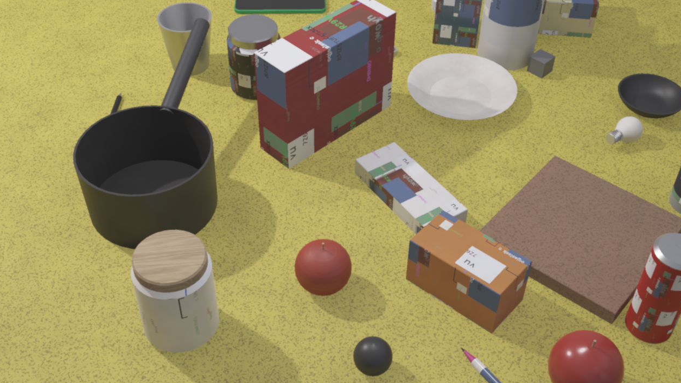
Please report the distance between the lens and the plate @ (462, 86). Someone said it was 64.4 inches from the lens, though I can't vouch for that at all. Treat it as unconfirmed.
52 inches
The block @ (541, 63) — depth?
52.3 inches
